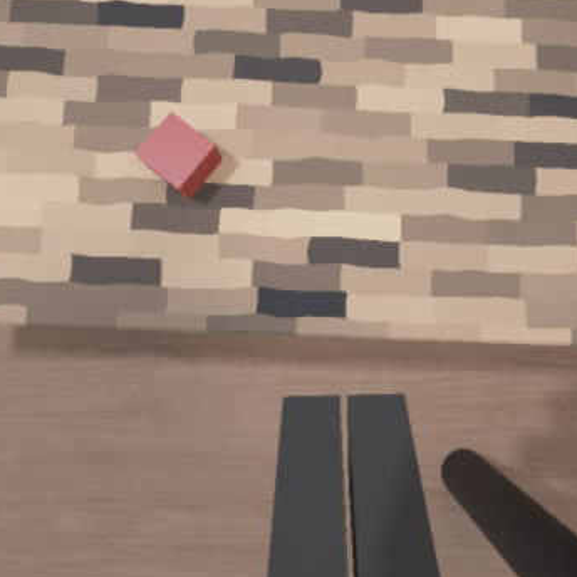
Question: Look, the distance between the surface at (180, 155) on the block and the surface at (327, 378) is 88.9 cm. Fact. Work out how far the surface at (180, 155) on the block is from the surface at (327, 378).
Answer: 88.9 cm

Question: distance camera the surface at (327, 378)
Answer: 118.5 cm

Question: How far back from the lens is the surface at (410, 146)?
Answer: 37.4 cm

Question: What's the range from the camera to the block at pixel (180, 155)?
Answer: 34.4 cm

